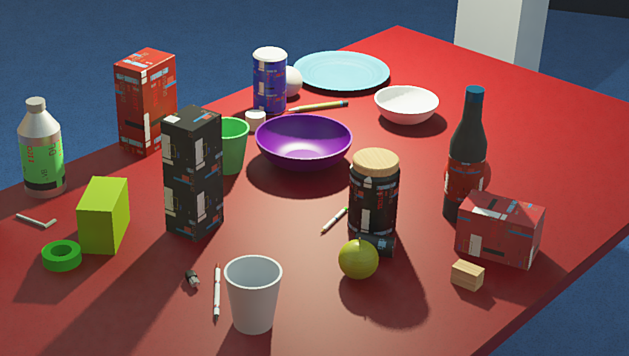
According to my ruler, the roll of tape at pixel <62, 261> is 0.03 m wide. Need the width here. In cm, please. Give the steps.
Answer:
Actual size ≈ 3.0 cm (from the question)
Answer: 3.0 cm
